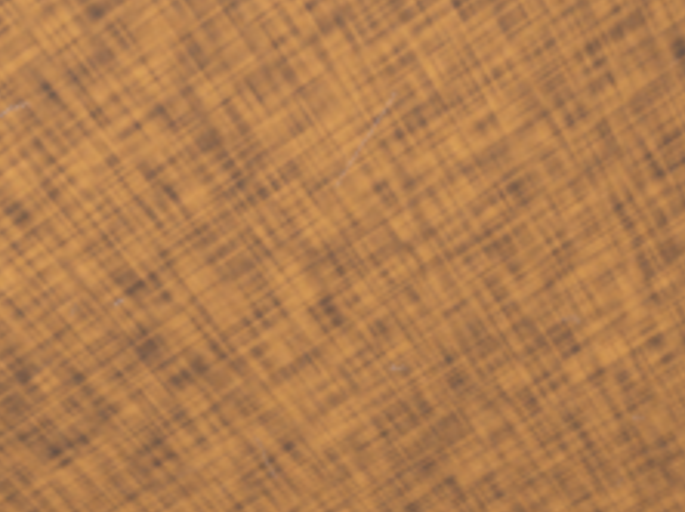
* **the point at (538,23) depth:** 27 centimetres
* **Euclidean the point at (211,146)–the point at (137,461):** 9 centimetres
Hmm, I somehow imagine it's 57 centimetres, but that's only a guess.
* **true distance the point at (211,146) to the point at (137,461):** 9 centimetres
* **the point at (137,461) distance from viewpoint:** 30 centimetres
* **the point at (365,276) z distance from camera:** 29 centimetres
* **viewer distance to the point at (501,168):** 29 centimetres
